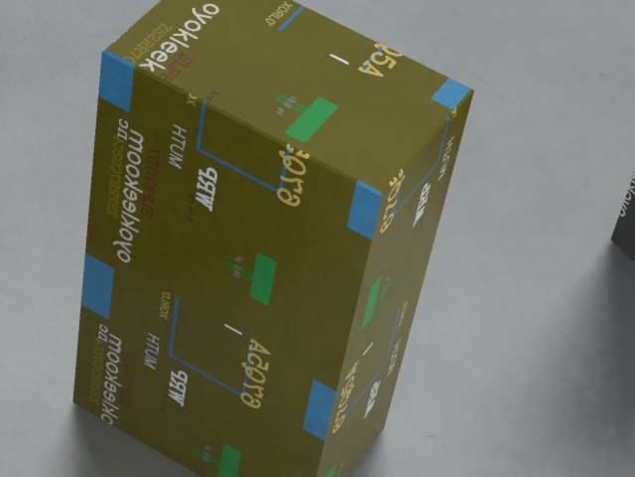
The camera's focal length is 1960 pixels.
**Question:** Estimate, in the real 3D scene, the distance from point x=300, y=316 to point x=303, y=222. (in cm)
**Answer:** Roughly 3.9 centimetres.

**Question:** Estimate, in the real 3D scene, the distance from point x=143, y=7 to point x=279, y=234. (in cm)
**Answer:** The distance is about 29.1 centimetres.

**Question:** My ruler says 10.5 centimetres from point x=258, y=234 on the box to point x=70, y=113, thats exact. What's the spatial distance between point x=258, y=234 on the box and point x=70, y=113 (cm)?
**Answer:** Using the given value, 10.5 centimetres.

